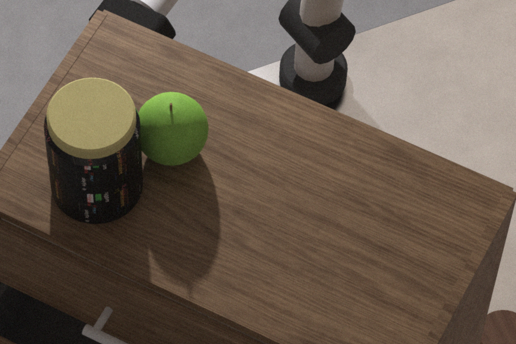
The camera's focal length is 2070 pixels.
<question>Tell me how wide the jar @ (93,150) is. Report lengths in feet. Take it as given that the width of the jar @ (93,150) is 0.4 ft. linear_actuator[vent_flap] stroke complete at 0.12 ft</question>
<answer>0.4 ft</answer>
